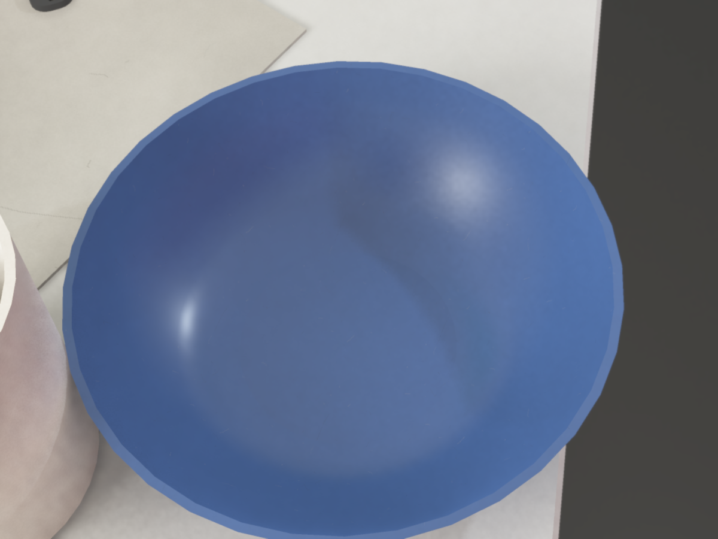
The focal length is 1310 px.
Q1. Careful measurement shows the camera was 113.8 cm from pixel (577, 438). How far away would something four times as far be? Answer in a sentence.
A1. Going by the figure you gave, it's 455.2 cm.

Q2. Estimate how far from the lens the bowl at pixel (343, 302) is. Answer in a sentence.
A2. The depth of the bowl at pixel (343, 302) is 48.6 cm.

